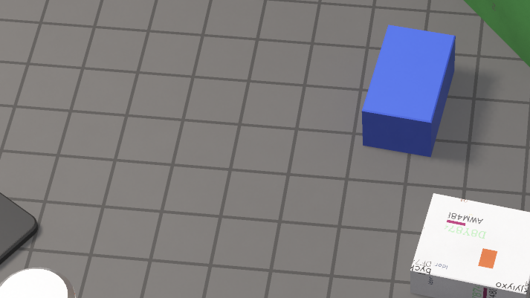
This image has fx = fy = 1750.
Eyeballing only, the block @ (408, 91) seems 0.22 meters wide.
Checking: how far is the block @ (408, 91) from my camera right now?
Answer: 1.32 meters or so.
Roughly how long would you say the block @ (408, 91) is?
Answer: That's around 0.1 meters.
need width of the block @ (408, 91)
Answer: Around 0.06 meters across.
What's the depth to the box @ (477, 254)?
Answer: The depth is 1.24 meters.
